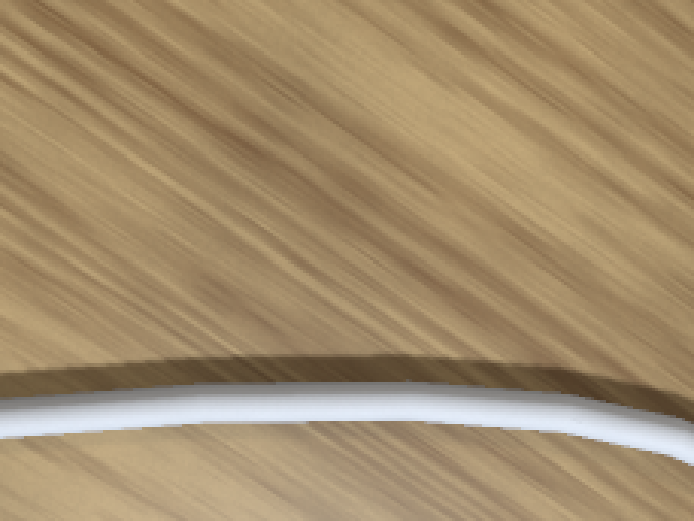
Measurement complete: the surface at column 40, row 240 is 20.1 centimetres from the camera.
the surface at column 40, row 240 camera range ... 20.1 centimetres.
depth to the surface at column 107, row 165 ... 20 centimetres.
